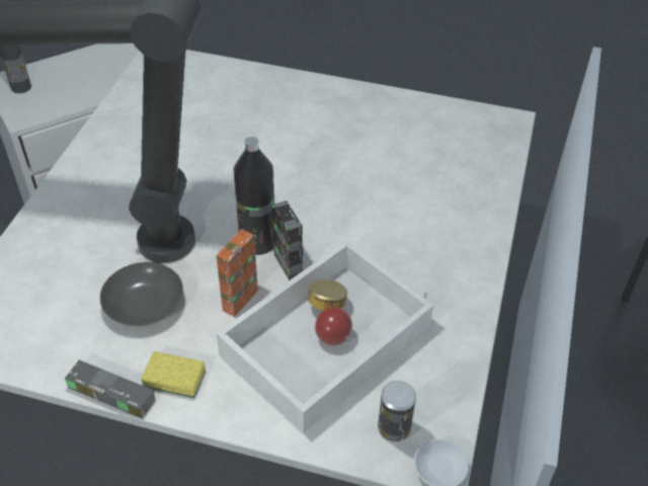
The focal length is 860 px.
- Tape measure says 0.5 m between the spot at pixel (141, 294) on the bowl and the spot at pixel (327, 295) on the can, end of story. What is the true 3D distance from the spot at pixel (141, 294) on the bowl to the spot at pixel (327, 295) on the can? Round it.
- 0.5 m
